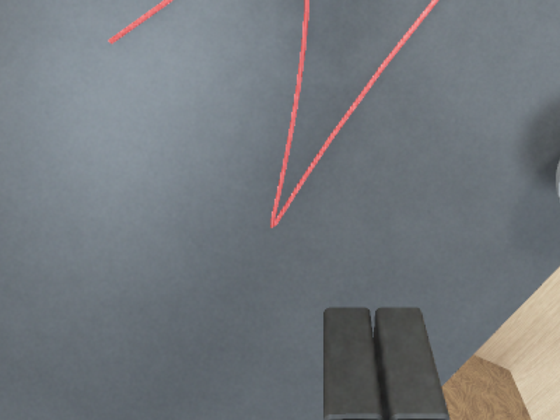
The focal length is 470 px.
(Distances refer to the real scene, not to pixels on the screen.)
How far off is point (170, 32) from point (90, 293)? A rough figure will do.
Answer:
Around 0.23 metres.
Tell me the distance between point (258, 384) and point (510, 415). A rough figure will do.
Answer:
1.39 metres
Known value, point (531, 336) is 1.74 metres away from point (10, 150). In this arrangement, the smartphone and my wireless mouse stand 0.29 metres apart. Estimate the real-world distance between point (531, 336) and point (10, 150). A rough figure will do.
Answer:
I get 1.74 metres.
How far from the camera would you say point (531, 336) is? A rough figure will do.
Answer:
Depth: 1.62 metres.
